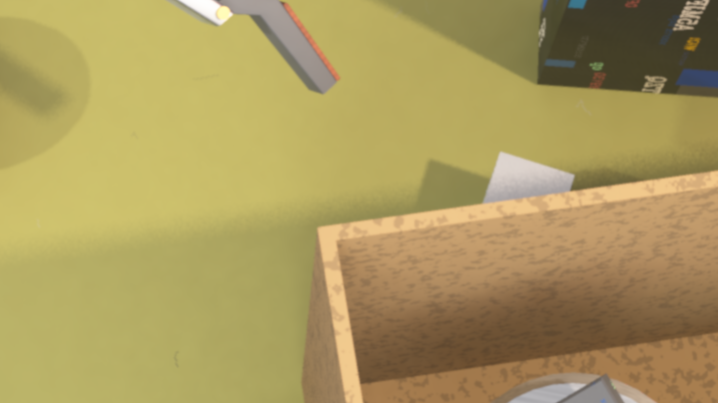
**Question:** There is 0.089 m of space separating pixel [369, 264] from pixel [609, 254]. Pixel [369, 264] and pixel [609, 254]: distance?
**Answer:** No need to estimate: it's 0.089 m.

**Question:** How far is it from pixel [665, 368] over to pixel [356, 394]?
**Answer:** It comes to 0.264 m.

